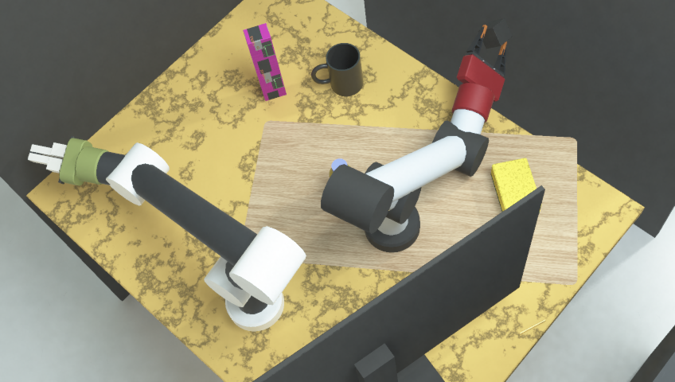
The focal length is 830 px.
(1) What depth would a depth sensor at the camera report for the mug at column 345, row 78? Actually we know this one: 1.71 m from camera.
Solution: 1.71 m, as you mentioned.
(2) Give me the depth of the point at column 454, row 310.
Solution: Depth: 1.32 m.
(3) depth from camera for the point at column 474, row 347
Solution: It's 1.5 m away.
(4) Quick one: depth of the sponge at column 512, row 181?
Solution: Depth: 1.6 m.
